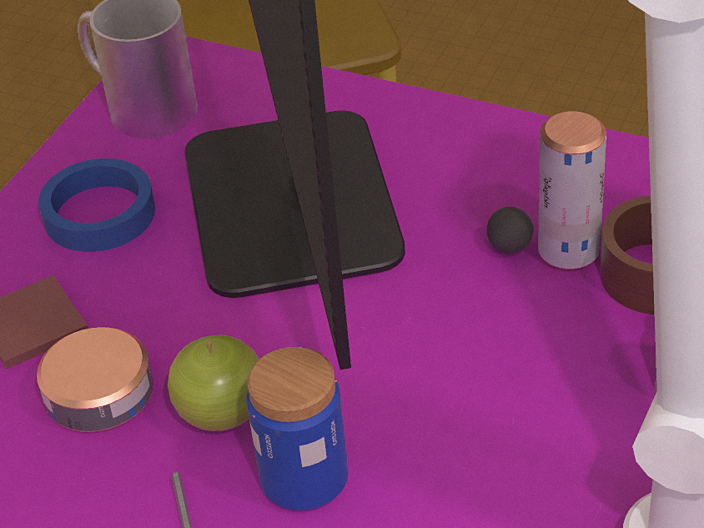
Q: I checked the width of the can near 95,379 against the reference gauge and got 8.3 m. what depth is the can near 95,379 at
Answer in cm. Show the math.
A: 8.3 m can't be right, so I'll go by the picture.
True size ≈ 8.3 cm
Edges: (40, 392), (150, 366)
Size in pixels = √((150 − 40)² + (392 − 366)²) = 113 px
Focal length ≈ 1560 px
Depth = focal length × true size ÷ size in pixels = 1560 × 8.3 ÷ 113 = 114.6 cm
